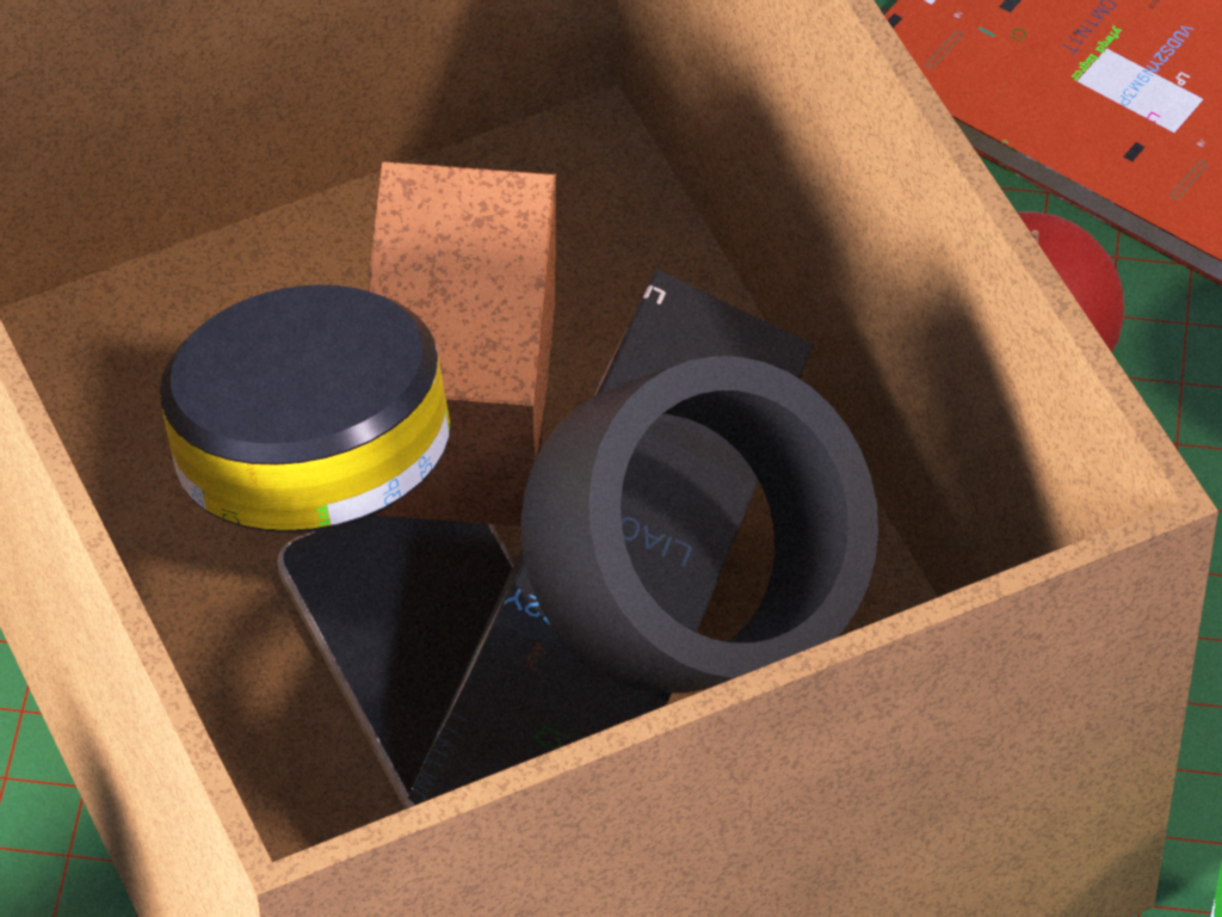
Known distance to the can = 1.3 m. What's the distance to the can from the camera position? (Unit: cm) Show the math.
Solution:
Depth ~ 130.0 cm (given)
No estimate is needed, so the answer is 130.0 cm.
